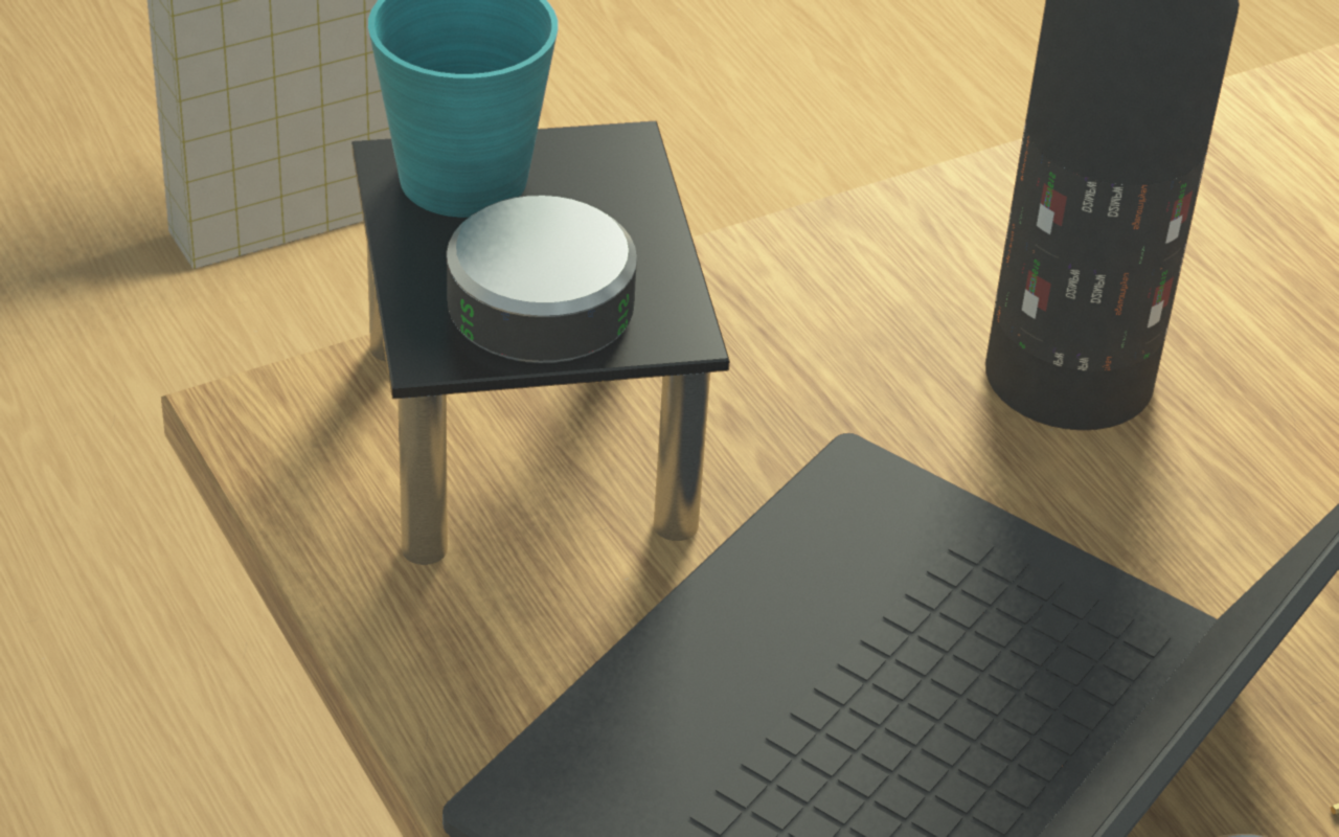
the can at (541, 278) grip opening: 83 mm
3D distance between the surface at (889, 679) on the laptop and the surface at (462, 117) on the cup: 320 mm
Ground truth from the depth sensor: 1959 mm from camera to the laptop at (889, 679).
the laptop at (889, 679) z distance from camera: 1959 mm
